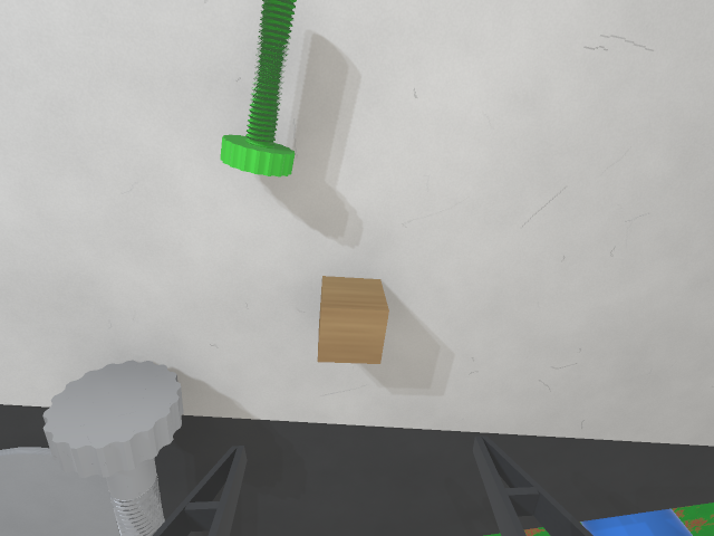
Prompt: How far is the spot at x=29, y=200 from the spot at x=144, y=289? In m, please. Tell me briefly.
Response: Close to 0.051 m.

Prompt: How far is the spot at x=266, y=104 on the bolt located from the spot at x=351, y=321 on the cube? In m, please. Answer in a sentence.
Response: They're about 0.081 m apart.

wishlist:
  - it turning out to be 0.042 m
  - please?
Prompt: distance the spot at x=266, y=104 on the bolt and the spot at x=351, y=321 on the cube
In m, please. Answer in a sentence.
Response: It's about 0.081 m.

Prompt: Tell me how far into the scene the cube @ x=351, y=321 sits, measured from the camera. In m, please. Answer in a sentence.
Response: The depth is 0.143 m.

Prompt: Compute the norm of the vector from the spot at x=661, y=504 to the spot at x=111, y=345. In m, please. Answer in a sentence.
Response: The distance is about 0.364 m.

